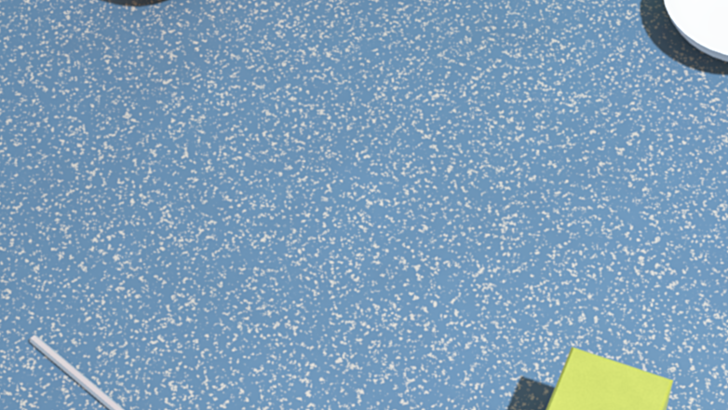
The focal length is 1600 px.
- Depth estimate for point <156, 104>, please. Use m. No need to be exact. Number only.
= 0.85
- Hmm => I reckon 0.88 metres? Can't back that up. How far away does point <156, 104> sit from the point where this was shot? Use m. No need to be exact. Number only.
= 0.85
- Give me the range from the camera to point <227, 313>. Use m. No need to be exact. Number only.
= 0.77
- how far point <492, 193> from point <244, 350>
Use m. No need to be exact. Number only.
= 0.15
